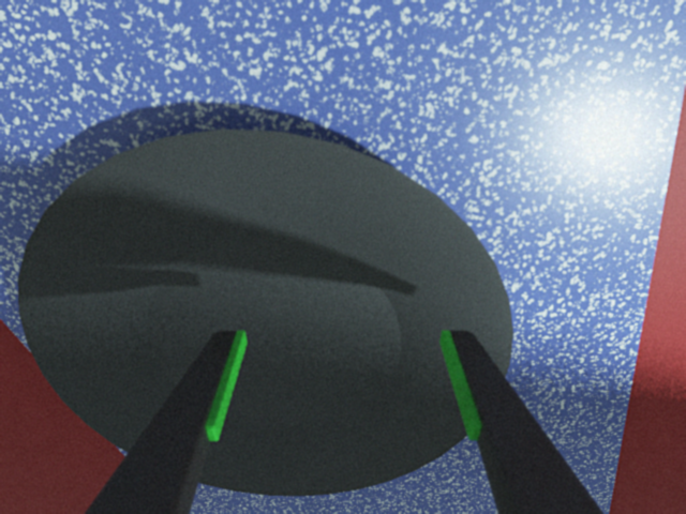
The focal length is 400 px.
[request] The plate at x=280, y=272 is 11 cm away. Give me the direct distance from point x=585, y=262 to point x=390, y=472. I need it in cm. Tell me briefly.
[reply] Straight line: 9.8 cm.
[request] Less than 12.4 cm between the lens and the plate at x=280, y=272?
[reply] Yes
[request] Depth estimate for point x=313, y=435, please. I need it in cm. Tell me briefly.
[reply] 14.5 cm from the camera.
